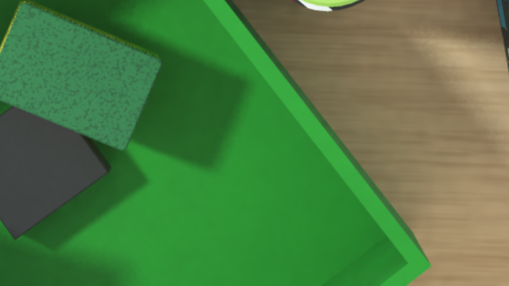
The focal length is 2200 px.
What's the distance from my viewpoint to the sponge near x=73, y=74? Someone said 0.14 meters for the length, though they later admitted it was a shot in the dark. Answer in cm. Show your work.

True size ~ 8.7 cm
Opposite edges: (1, 45), (145, 105)
Size in pixels = sqrt((145 - 1)**2 + (105 - 45)**2) = 156 px
Depth = focal length * true size / size in pixels = 2200 * 8.7 / 156 = 122.7 cm
